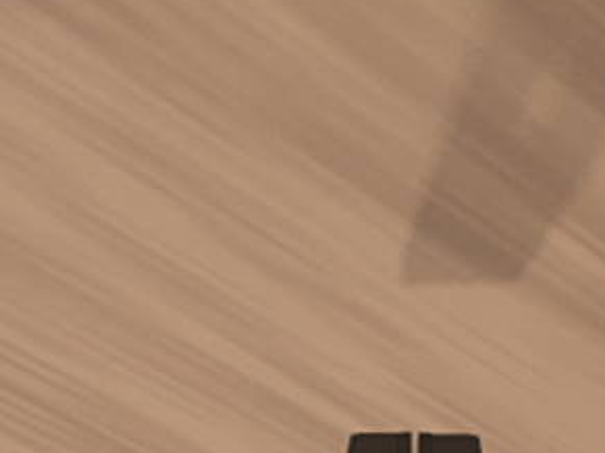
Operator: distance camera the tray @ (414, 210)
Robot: 13.1 centimeters, roughly.
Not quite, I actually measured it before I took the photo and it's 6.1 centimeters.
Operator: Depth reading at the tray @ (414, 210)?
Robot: No need to estimate: it's 6.1 centimeters.
